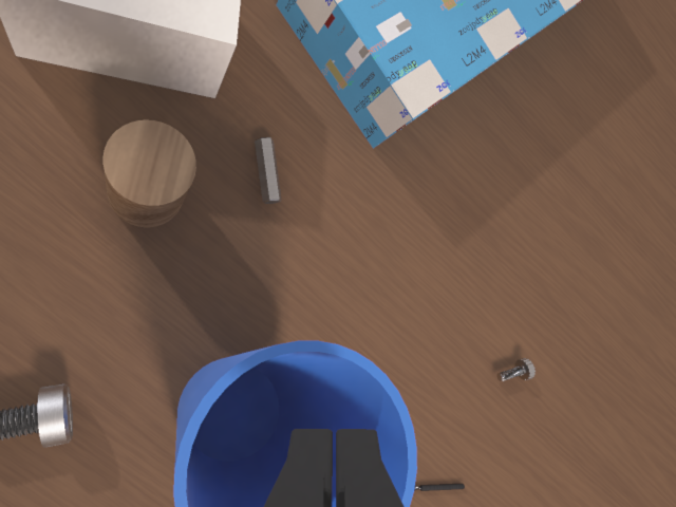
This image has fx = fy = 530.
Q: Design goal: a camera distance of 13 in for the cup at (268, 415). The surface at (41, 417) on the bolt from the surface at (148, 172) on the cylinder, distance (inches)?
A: 3.9
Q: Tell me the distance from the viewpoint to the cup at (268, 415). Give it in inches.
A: 9.7
